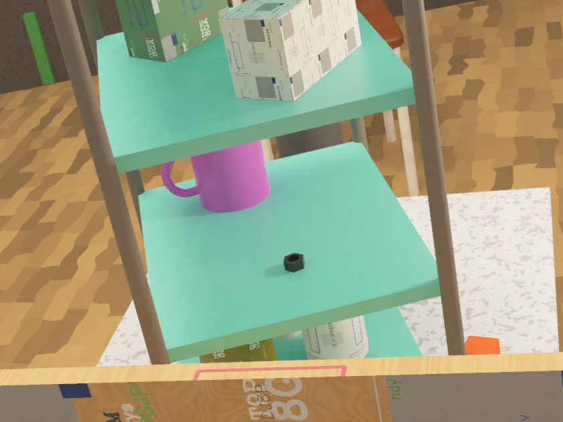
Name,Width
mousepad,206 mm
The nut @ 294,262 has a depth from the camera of 1075 mm.
